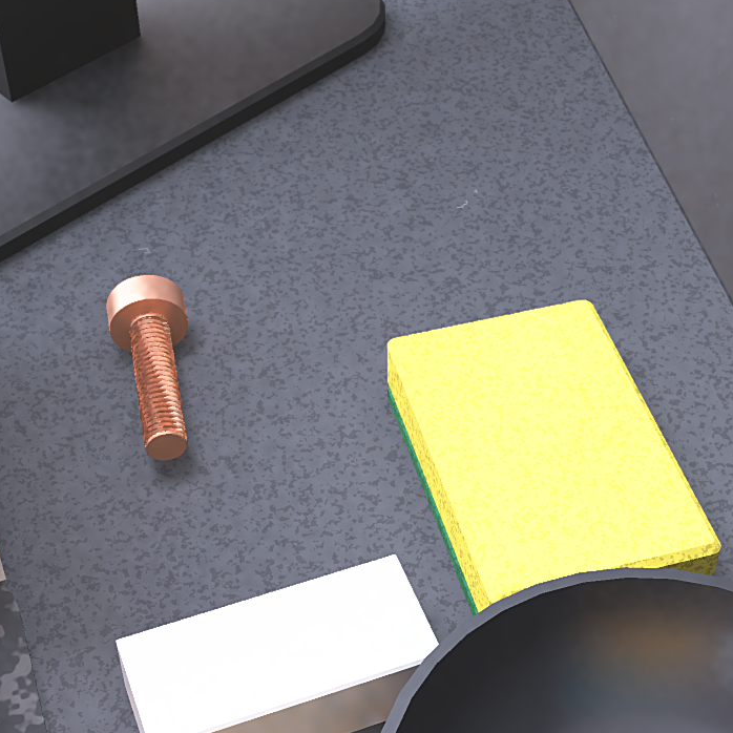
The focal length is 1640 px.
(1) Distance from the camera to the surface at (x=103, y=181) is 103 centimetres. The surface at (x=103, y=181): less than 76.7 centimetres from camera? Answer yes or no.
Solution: no
